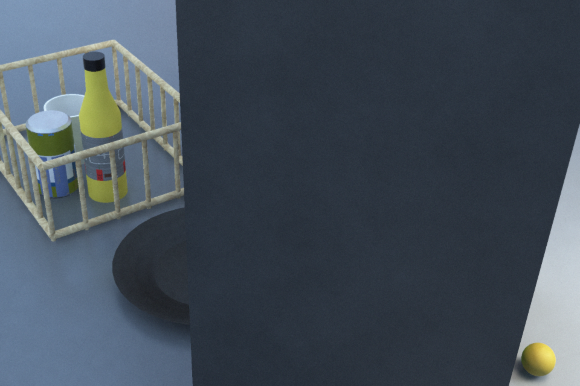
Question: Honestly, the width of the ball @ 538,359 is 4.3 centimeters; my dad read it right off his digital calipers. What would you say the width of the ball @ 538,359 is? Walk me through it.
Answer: Physical span = 4.3 cm, as given
Answer: 4.3 cm
